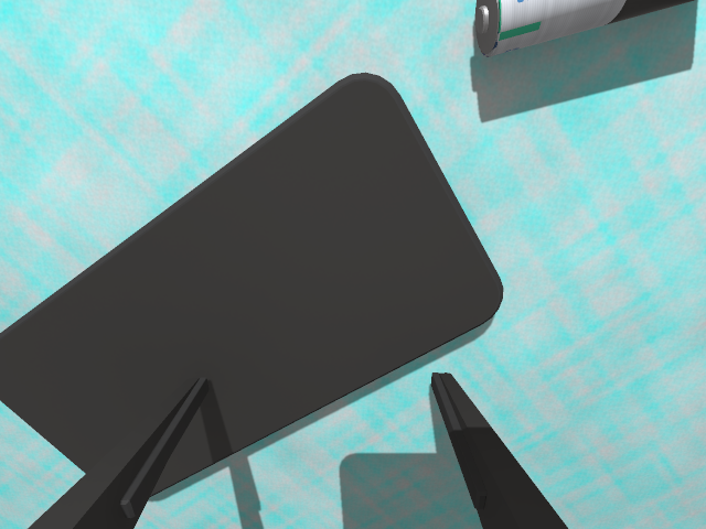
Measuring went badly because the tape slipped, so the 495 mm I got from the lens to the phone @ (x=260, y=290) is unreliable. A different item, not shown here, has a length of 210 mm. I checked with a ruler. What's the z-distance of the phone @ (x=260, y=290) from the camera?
Relative to the camera, the phone @ (x=260, y=290) sits at a depth of 89 mm.
